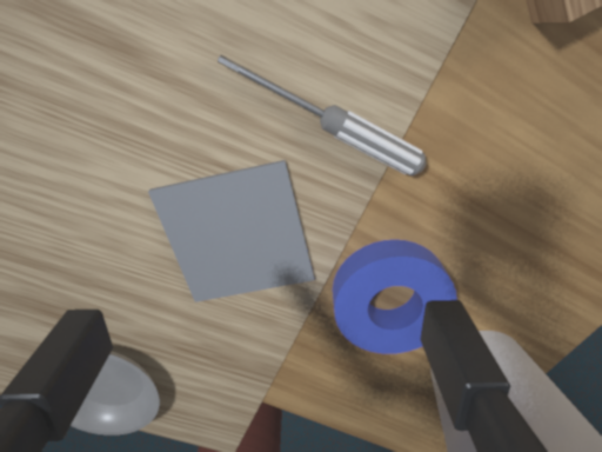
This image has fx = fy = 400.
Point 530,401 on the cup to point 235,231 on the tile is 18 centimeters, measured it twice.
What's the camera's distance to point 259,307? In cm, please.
25.4
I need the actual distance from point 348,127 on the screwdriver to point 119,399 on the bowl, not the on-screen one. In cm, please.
25
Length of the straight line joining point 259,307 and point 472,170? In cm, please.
15
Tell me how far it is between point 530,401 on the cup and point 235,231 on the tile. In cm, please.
18
